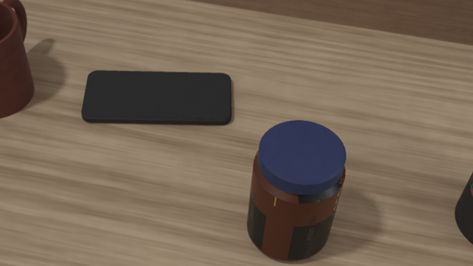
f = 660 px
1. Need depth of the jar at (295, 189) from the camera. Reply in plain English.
About 46.5 centimeters from the camera.
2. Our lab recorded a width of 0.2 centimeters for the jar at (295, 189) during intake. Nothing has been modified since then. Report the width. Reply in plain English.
It looks closer to 6.6 centimeters, so I'd double-check that 0.2 centimeters.
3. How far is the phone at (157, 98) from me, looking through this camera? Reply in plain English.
It's 64.2 centimeters away.
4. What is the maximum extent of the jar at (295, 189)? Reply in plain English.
Looks like 11.2 centimeters.
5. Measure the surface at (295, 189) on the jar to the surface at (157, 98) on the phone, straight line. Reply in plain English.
Estimated: 22.9 centimeters.
